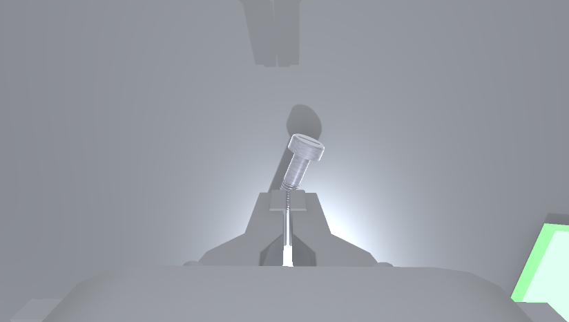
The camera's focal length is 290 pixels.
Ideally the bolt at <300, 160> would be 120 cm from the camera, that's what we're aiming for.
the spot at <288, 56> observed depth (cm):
15.1
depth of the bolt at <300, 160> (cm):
15.6
